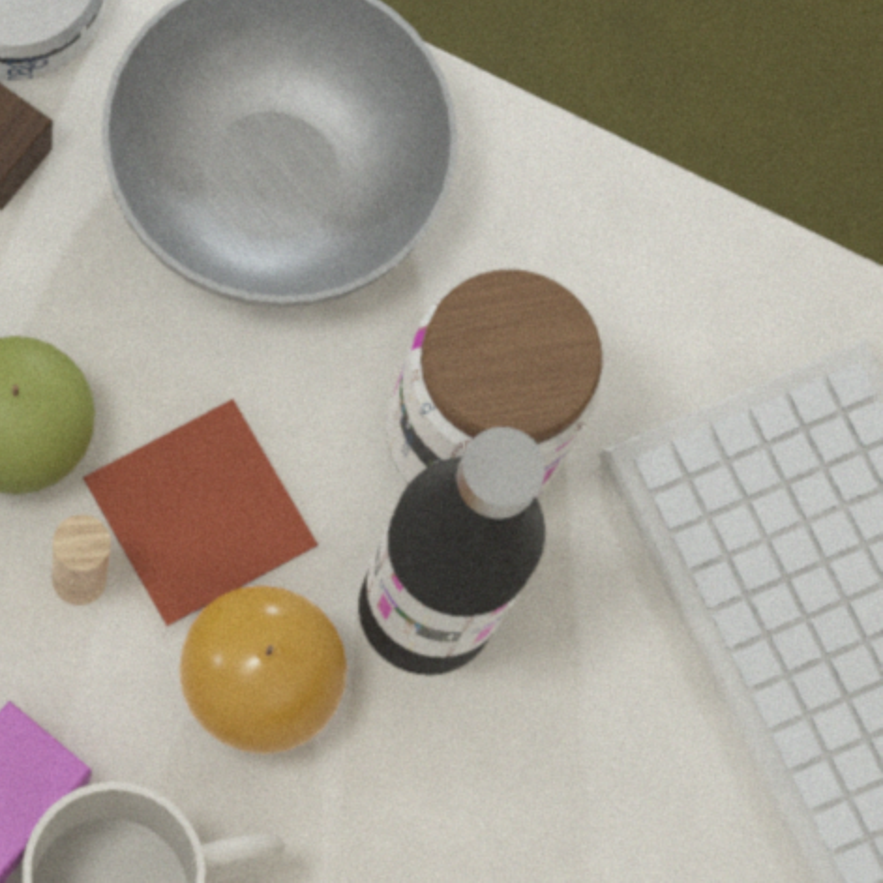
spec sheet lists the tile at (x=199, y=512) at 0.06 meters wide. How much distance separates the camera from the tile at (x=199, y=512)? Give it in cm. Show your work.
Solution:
True span = 6.0 cm (given)
Opposite edges: (124, 552), (274, 471)
Span in the image = sqrt((274 - 124)**2 + (552 - 471)**2) = 170 px
Focal length ~ 3150 px
Distance from the camera = focal length * true span / span in the image = 3150 * 6.0 / 170 = 111.2 cm
